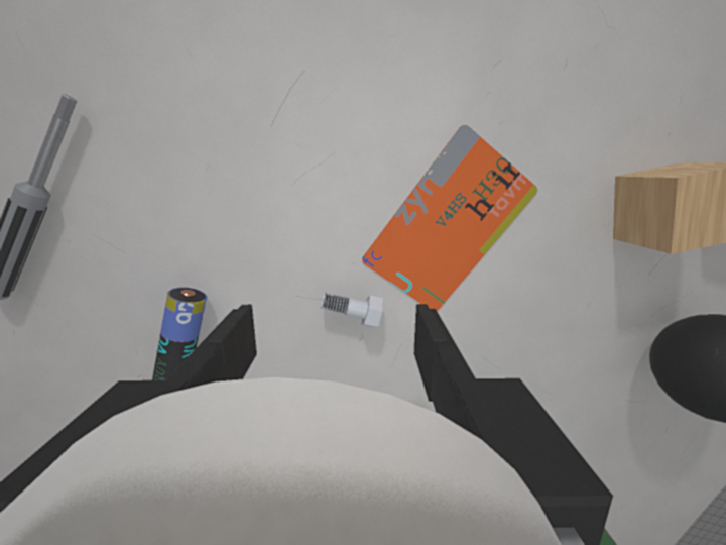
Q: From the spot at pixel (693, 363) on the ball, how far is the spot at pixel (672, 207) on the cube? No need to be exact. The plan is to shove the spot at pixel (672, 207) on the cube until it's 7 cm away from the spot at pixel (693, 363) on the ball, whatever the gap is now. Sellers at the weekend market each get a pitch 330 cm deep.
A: 8 cm
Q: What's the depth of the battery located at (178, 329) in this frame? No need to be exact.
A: 17 cm
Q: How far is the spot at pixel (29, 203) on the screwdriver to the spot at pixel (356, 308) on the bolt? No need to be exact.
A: 16 cm
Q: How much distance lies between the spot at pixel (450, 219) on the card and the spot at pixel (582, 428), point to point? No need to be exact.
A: 17 cm
